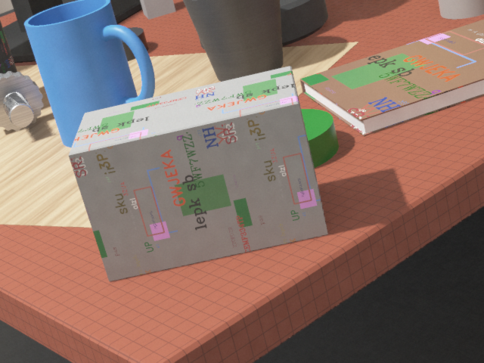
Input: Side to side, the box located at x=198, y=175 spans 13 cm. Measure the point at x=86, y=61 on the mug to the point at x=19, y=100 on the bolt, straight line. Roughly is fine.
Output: 10 cm
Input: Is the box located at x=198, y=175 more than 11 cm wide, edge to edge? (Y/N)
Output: Y
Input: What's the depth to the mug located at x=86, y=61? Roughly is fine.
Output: 81 cm
